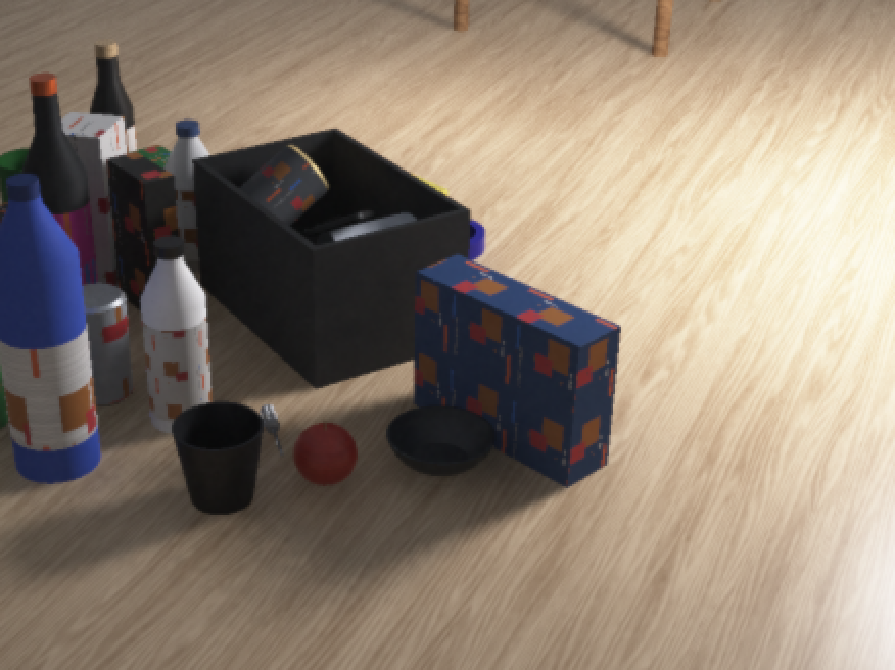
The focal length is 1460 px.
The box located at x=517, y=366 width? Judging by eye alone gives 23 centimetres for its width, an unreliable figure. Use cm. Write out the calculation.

Depth ≈ 147.0 cm
Edges: (488, 421), (545, 292)
Span in pixels = √((545 - 488)² + (421 - 292)²) = 141 px
Real span = depth · span in pixels / focal length = 147.0 · 141 / 1460 = 14.2 cm
